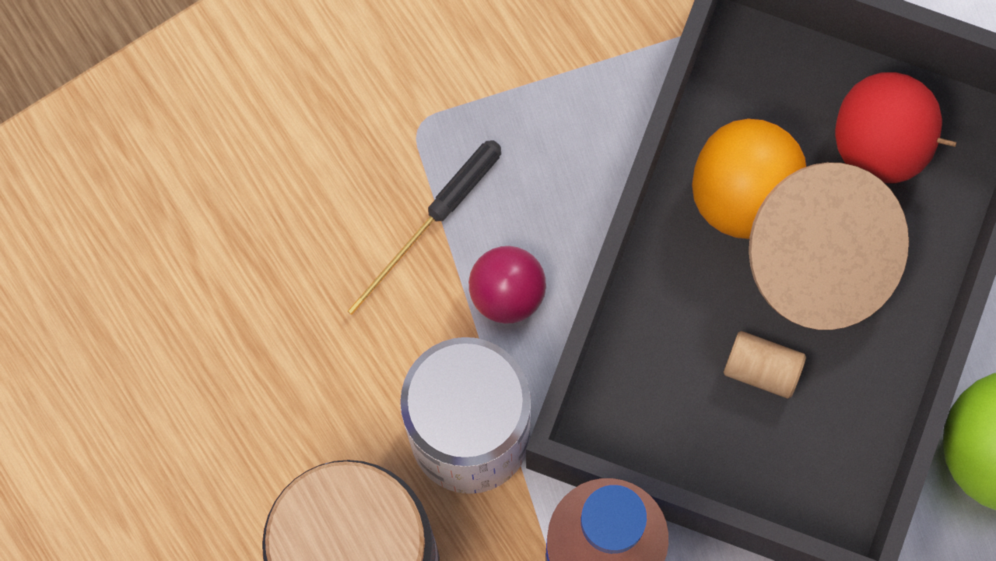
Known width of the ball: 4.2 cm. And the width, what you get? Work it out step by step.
True size ≈ 4.2 cm (your figure)
So the width is 4.2 cm.
